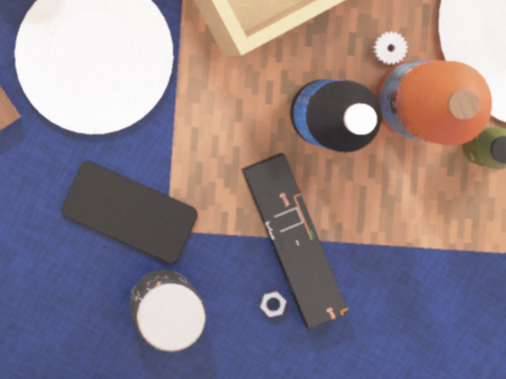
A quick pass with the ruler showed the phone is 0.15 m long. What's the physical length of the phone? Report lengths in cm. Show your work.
Real size ≈ 15.0 cm (given)
So the length is 15.0 cm.
